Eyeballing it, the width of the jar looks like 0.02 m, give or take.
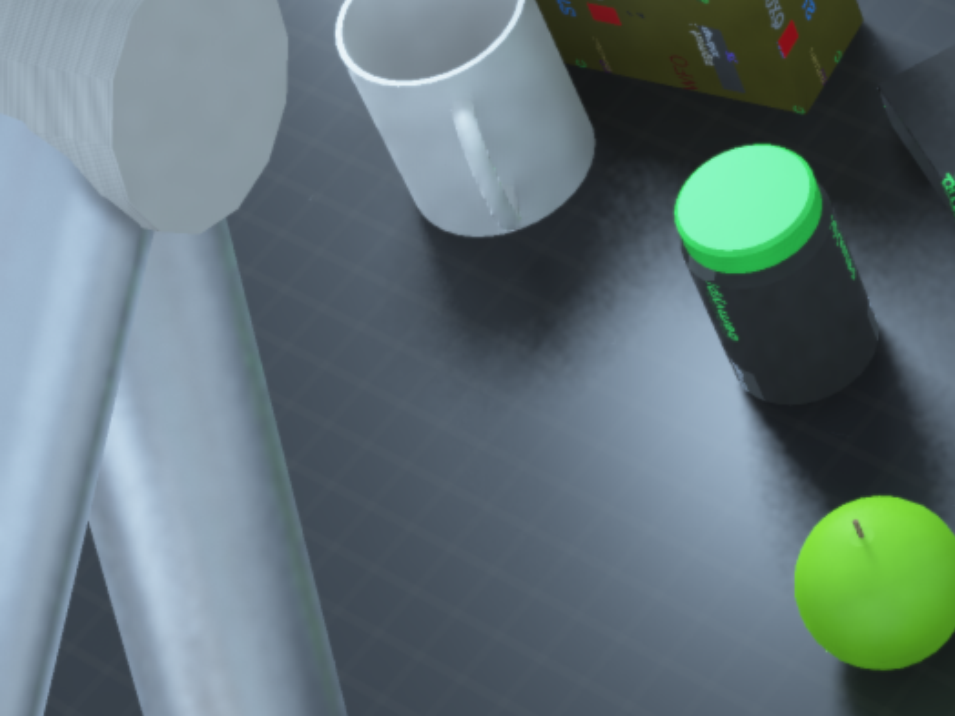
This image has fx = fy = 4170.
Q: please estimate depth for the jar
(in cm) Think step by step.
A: Actual span: about 6.6 cm
Opposite edges: (703, 303), (847, 246)
Span in pixels = sqrt((847 - 703)^2 + (303 - 246)^2) = 155 px
Distance from the camera = focal length * actual span / span in pixels = 4170 * 6.6 / 155 = 177.6 cm
